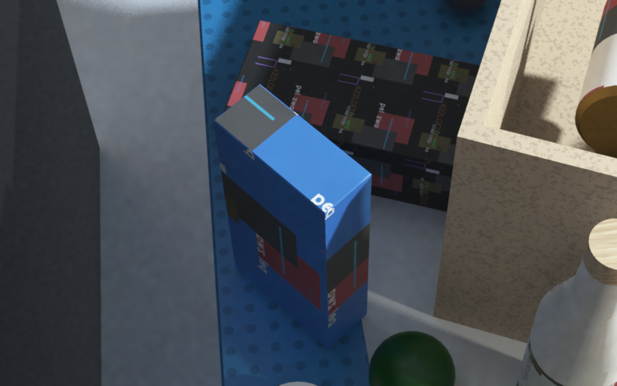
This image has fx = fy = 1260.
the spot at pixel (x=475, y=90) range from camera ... 0.7 m.
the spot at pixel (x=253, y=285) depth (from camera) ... 0.89 m.
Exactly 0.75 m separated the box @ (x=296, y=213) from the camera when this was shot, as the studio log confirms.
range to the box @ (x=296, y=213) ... 0.75 m.
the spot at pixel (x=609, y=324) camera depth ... 0.68 m.
